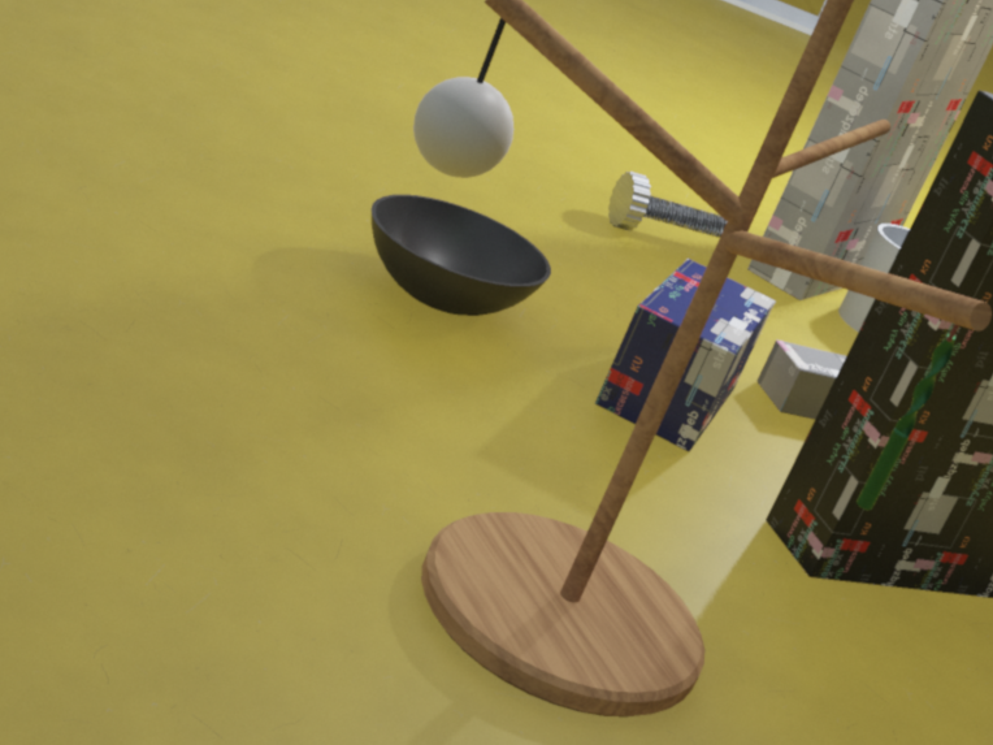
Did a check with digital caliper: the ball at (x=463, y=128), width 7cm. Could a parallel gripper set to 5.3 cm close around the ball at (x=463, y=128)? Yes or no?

No.

